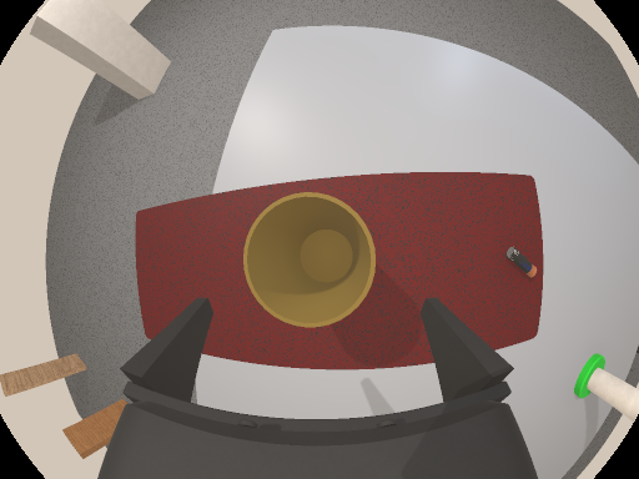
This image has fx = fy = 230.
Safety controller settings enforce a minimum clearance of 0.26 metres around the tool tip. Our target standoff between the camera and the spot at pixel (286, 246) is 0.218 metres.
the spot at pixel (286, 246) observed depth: 0.204 metres
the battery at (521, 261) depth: 0.186 metres
